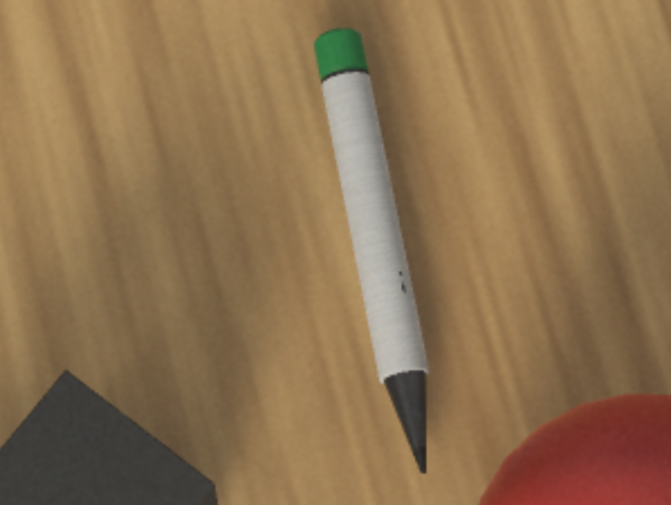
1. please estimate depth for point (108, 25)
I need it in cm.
58.1
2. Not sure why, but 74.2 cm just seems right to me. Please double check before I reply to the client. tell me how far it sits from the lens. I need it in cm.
58.1
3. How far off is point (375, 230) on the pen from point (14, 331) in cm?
7.7
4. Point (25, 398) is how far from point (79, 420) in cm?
4.1
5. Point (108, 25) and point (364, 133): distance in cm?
6.1
